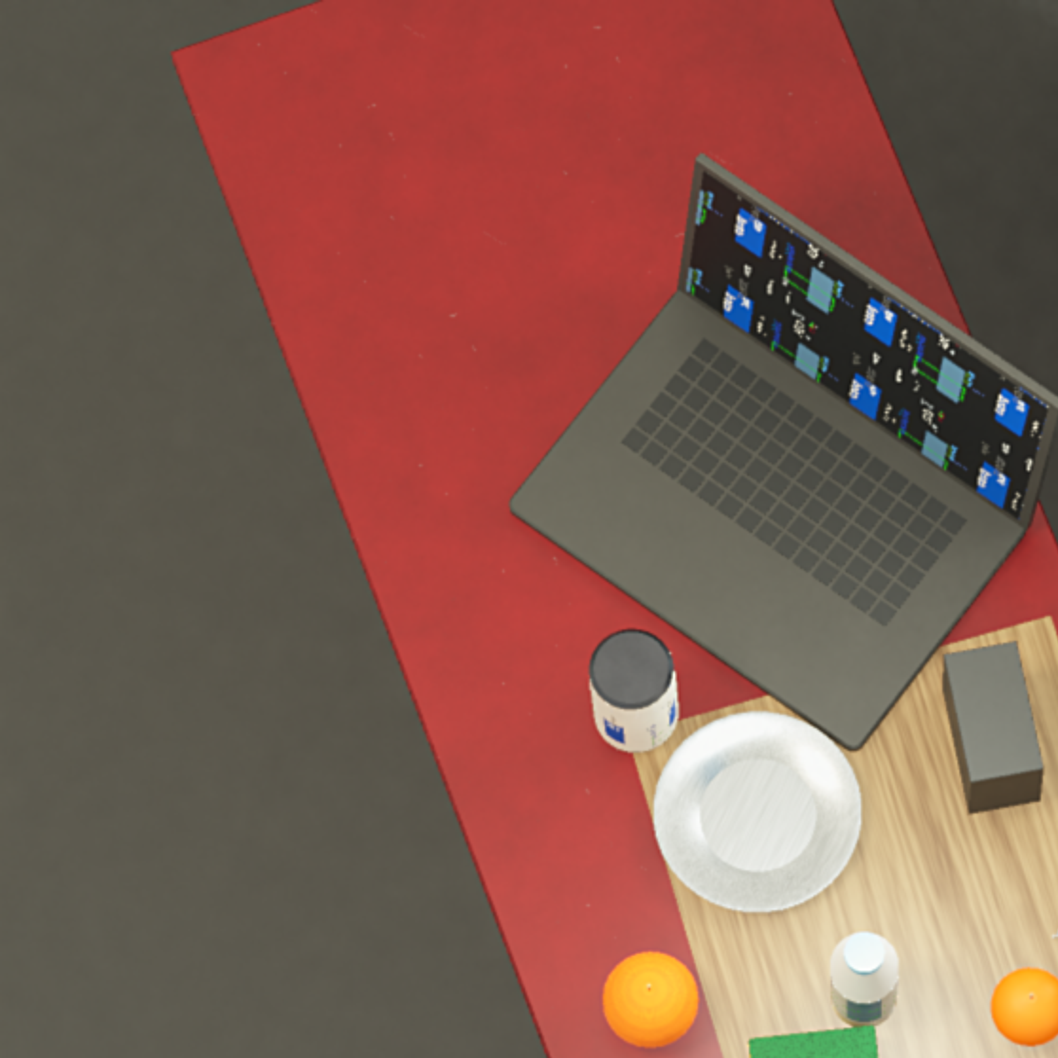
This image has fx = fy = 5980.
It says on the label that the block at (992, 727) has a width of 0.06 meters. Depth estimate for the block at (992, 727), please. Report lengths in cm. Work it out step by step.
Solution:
Physical size = 6.0 cm (your figure)
Opposite edges: (951, 736), (1031, 719)
Size in the image = √((1031 - 951)² + (736 - 719)²) = 82 px
Distance from the camera = focal length × physical size / size in the image = 5980 × 6.0 / 82 = 437.6 cm
